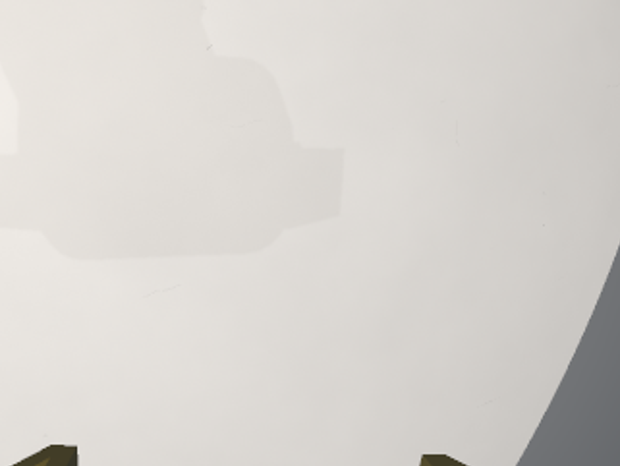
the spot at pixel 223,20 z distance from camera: 195 millimetres
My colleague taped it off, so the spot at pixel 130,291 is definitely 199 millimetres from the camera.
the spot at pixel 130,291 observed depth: 199 millimetres
